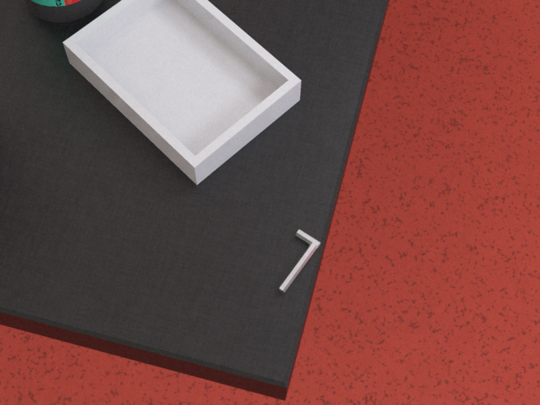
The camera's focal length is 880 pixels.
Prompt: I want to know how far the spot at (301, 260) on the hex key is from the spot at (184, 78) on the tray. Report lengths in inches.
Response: 5.1 inches

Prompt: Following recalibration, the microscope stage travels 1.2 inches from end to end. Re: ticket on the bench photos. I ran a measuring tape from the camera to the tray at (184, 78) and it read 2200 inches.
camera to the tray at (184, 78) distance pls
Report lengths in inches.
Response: 2200 inches can't be right. It looks like about 19.7 inches.

